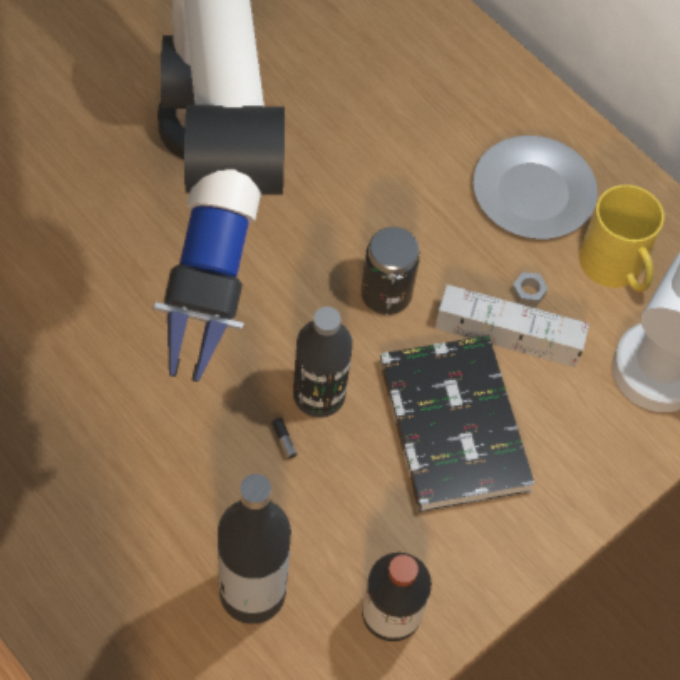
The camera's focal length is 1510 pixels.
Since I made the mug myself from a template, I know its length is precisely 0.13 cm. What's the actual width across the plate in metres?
0.16 metres
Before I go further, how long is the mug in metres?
That 0.13 cm doesn't fit this picture. I'd estimate 0.13 metres.
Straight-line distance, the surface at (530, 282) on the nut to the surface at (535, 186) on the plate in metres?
0.15 metres
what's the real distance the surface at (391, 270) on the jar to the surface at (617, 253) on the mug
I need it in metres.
0.29 metres
